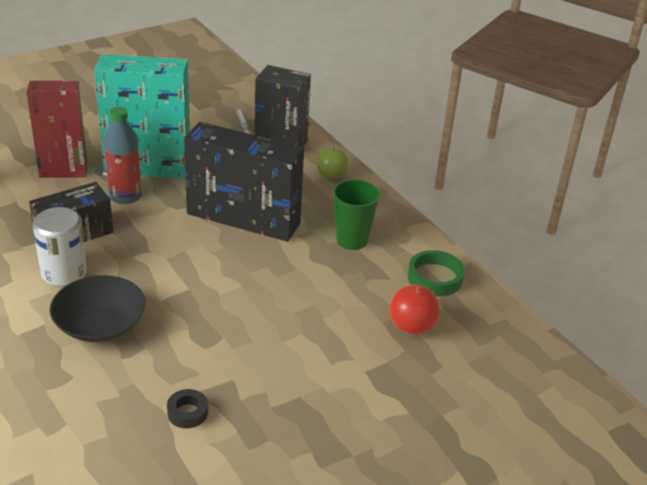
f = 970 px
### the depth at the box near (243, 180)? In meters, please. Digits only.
1.65

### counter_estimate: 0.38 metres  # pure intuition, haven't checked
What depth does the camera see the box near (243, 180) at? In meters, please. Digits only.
1.65

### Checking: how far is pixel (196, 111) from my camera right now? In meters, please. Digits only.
2.03

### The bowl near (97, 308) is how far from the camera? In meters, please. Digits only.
1.53

